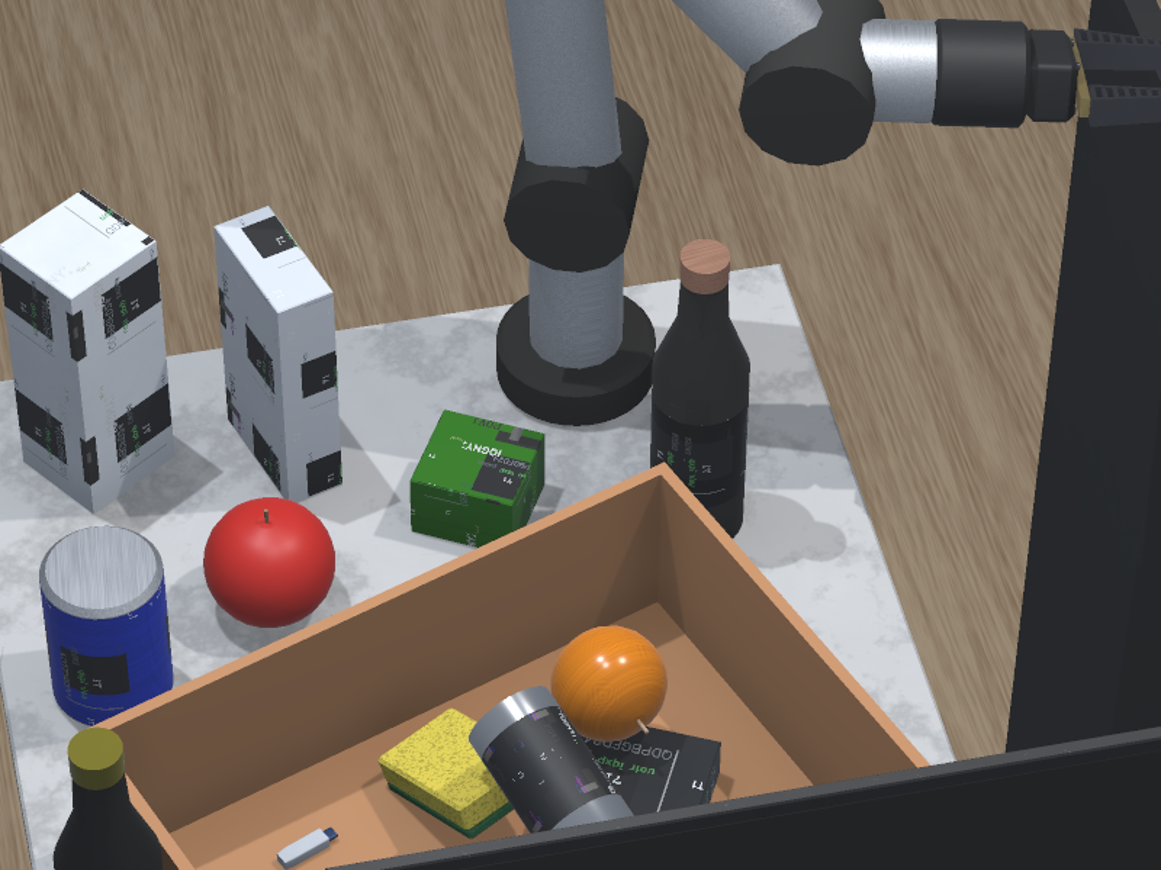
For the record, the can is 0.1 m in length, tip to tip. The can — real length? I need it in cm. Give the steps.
Physical span ≈ 10.0 cm (given)
So the length is 10.0 cm.
